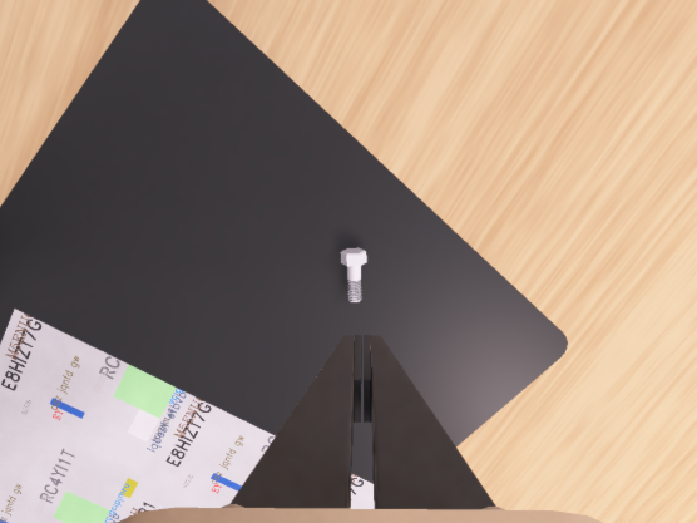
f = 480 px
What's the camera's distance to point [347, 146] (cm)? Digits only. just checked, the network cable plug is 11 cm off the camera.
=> 26
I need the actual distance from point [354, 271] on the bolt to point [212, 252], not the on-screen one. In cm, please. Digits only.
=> 8
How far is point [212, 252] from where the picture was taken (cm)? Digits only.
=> 28
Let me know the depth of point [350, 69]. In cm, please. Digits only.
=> 25
